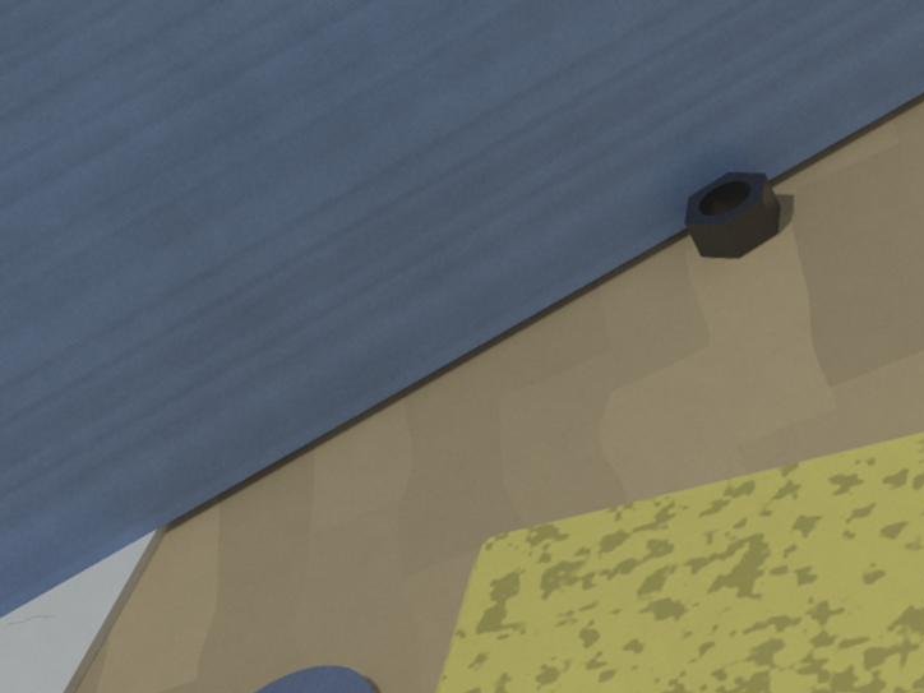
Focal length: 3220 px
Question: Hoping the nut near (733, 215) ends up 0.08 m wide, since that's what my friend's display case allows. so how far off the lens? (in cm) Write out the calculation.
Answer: Physical span ≈ 1.4 cm
Opposite edges: (691, 236), (774, 195)
Apparent span = sqrt((774 - 691)^2 + (236 - 195)^2) = 93 px
Distance from the camera = focal length * physical span / apparent span = 3220 * 1.4 / 93 = 48.5 cm
